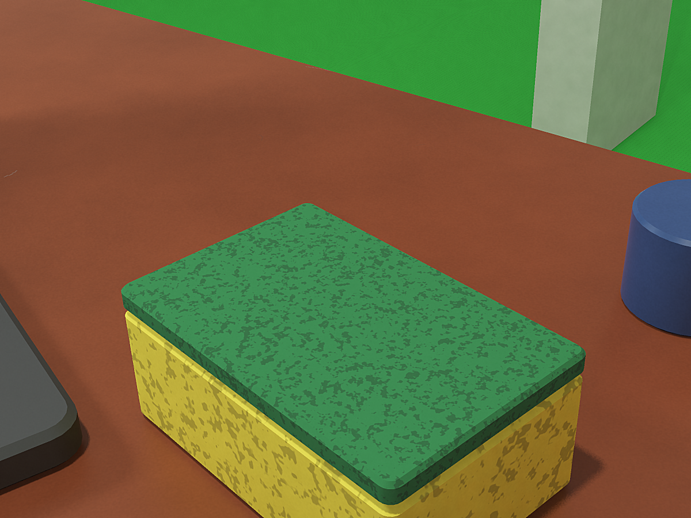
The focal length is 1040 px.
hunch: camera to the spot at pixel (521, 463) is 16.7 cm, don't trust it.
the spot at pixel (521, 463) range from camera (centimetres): 21.8
